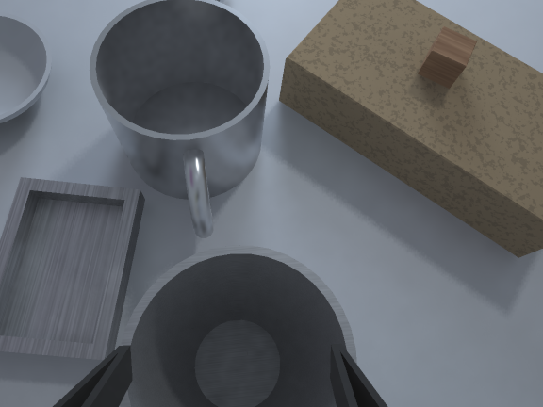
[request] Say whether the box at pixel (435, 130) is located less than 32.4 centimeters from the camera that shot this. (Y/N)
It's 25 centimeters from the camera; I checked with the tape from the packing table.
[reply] Y
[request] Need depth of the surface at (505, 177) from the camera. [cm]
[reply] 24.2 centimeters
